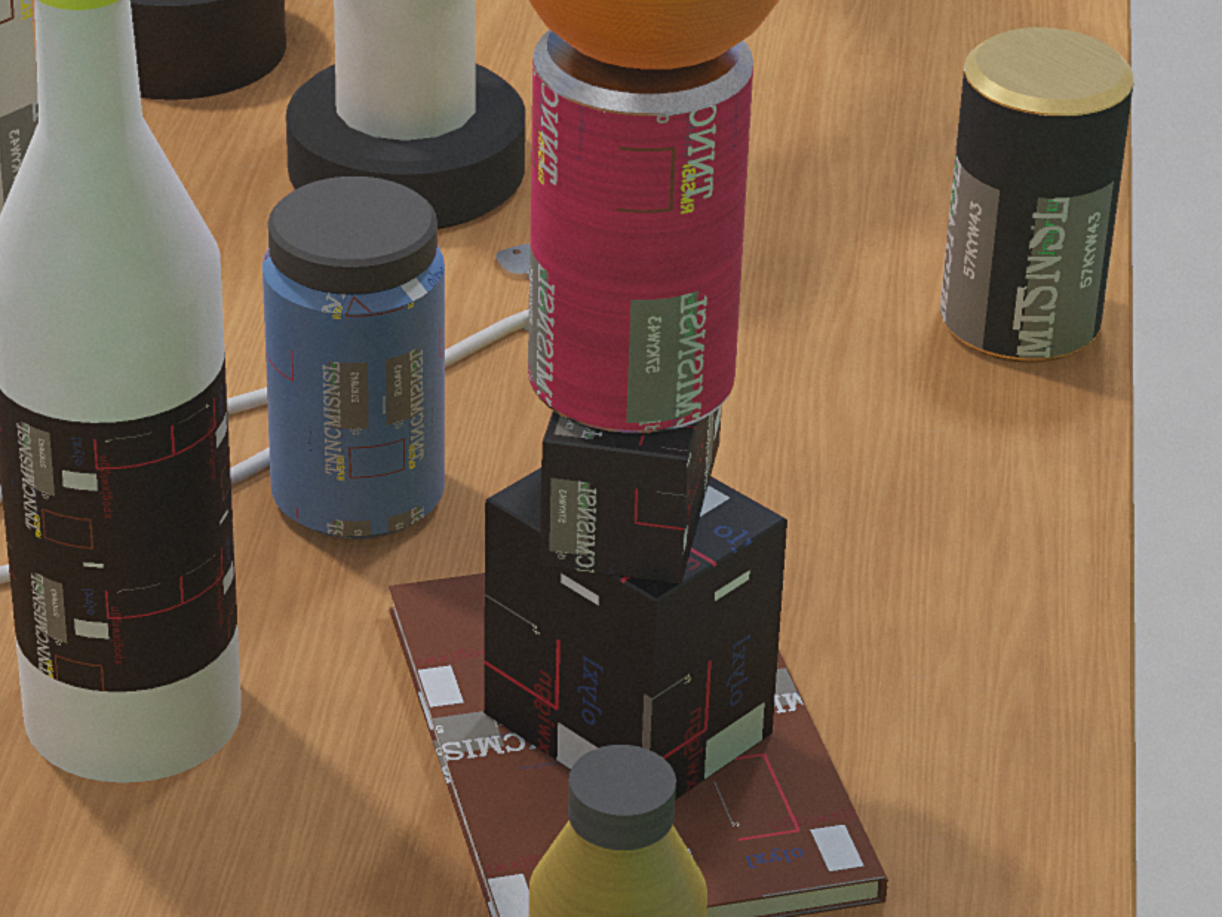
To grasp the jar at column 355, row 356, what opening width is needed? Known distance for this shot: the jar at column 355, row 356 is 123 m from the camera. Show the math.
123 m can't be right, so I'll go by the picture.
Distance from the camera ≈ 123.0 cm
Endpoints: (266, 357), (444, 357)
Span in the image = 444 - 266 = 178 px
Focal length ≈ 3370 px
Actual span = distance from the camera * span in the image / focal length = 123.0 * 178 / 3370 = 6.5 cm
